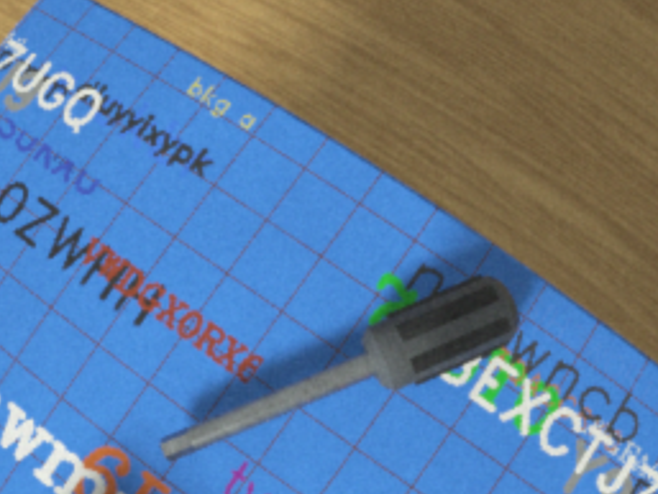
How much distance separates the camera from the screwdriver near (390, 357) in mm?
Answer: 202
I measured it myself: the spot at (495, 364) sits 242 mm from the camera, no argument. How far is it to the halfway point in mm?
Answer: 121
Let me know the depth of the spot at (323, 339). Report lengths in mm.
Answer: 245
